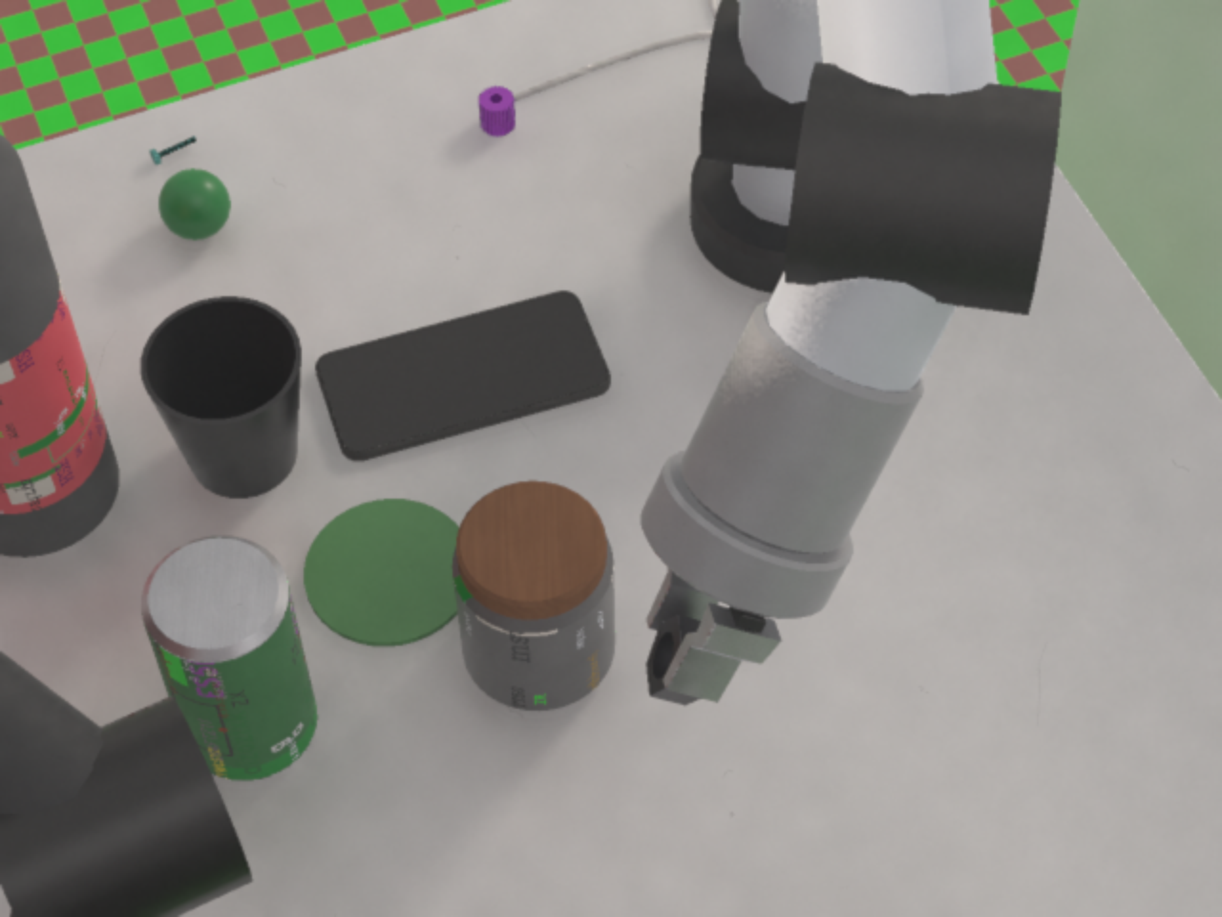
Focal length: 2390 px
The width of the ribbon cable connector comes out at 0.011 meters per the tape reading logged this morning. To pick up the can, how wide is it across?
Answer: 0.063 meters.
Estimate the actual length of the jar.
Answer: 0.114 meters.
